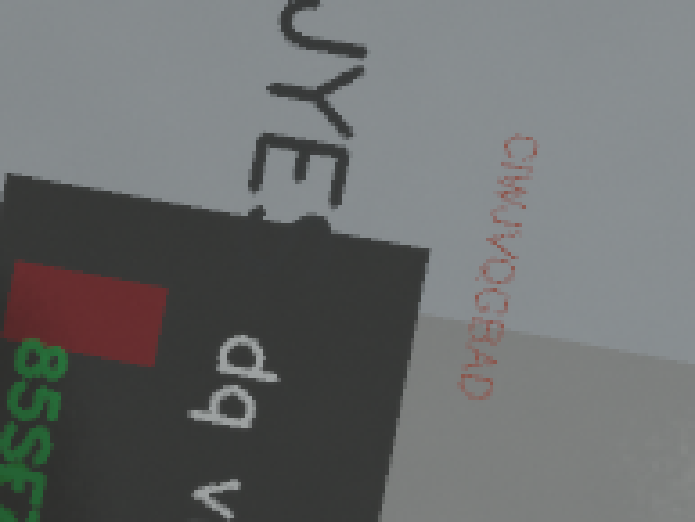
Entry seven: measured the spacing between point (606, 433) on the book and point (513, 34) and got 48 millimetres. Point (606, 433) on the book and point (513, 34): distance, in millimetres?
48
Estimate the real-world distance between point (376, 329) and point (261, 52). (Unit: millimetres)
36
